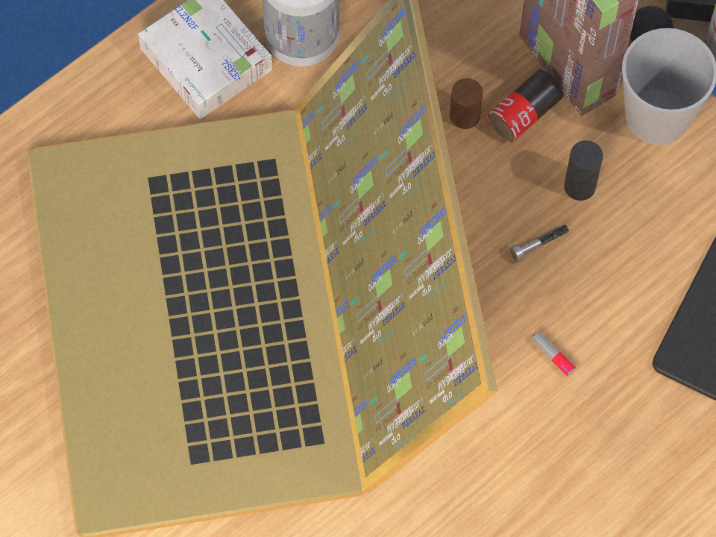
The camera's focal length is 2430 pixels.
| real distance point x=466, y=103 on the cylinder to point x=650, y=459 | 34 cm. |
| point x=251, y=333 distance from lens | 203 cm. |
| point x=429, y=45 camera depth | 215 cm. |
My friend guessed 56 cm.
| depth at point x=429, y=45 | 215 cm. |
